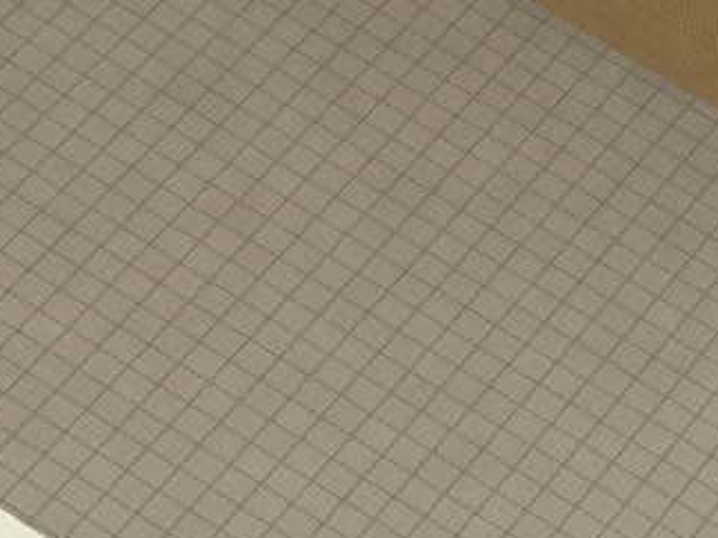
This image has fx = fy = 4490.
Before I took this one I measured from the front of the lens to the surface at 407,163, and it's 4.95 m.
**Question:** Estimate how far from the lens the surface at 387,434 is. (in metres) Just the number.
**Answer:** 4.69

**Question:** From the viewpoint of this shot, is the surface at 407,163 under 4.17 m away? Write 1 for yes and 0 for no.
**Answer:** 0

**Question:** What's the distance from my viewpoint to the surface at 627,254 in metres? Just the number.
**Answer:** 4.92

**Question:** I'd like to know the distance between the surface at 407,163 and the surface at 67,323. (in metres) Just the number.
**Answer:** 0.46

